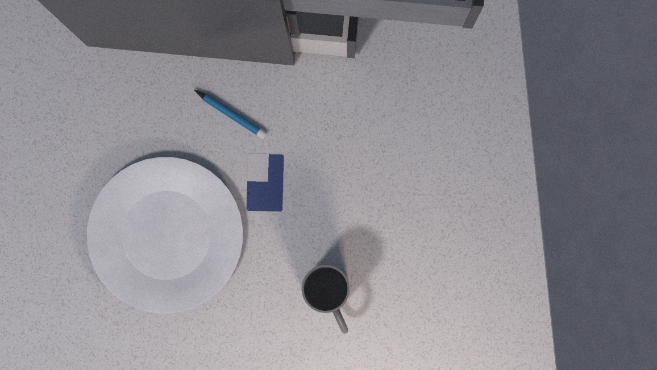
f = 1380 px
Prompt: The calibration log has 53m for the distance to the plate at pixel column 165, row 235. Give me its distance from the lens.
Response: That 53m doesn't fit this picture. I'd estimate 2.06m.

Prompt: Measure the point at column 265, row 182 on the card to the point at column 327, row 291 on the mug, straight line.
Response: about 0.19m

